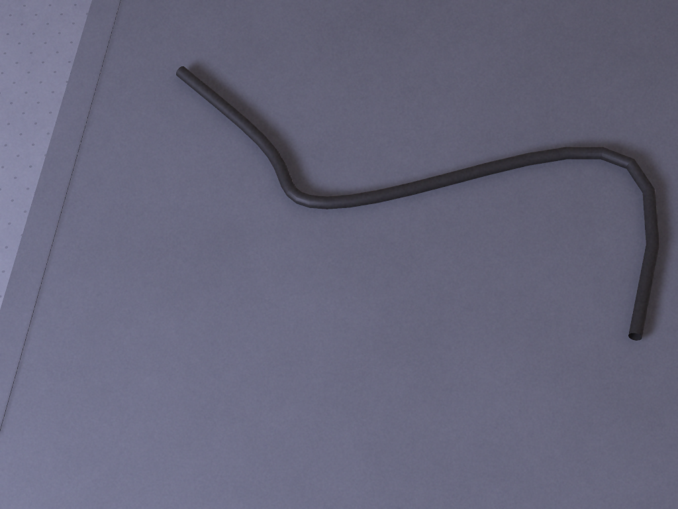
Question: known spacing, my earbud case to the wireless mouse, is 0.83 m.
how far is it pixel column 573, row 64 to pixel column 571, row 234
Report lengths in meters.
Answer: Roughly 0.096 metres.

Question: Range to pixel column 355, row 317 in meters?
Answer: Roughly 0.531 metres.

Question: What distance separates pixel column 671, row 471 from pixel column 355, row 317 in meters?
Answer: Roughly 0.137 metres.

